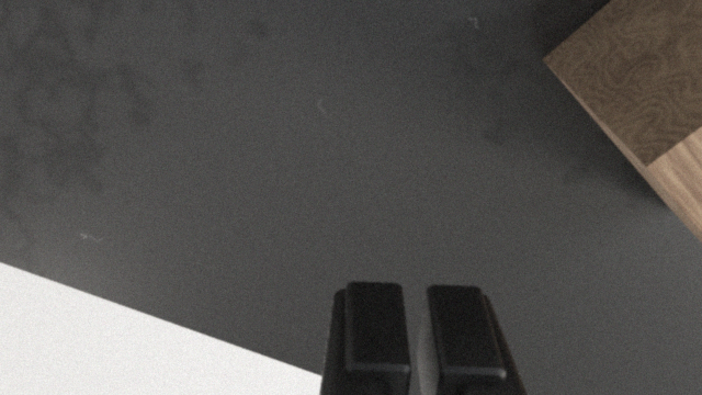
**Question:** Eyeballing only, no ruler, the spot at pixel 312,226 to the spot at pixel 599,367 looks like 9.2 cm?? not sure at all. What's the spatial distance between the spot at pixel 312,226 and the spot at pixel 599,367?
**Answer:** 12.7 cm

